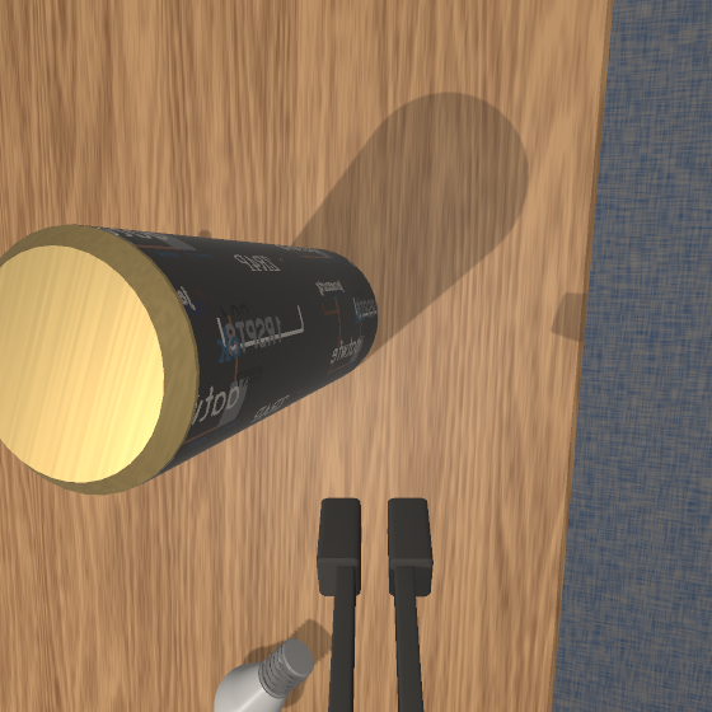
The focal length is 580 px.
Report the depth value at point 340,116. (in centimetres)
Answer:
Around 22.2 cm.
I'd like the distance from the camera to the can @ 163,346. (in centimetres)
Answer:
Around 10.3 cm.
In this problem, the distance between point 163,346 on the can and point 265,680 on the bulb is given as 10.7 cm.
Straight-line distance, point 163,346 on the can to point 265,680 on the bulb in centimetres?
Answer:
10.7 cm.
